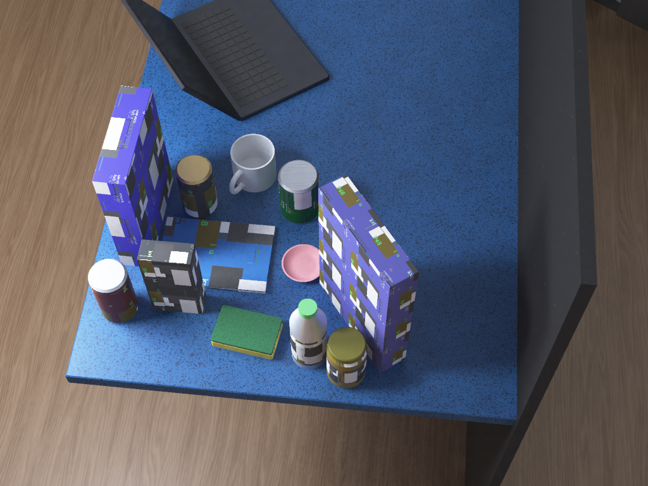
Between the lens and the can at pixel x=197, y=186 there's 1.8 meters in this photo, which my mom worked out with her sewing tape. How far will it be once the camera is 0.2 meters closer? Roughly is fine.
1.6 meters.

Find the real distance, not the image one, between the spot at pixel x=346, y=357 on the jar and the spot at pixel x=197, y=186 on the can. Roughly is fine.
Approx. 0.4 meters.

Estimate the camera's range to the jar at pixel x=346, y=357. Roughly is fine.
Approx. 1.6 meters.

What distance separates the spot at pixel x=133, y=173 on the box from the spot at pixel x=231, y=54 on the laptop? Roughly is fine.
Approx. 0.5 meters.

